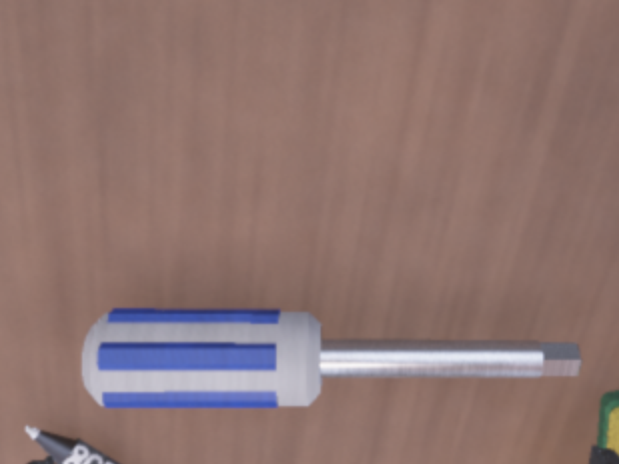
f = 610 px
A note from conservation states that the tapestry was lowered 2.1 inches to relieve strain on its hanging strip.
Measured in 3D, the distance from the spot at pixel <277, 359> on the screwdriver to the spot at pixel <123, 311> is 1.6 inches.
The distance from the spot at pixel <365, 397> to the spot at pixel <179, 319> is 2.3 inches.
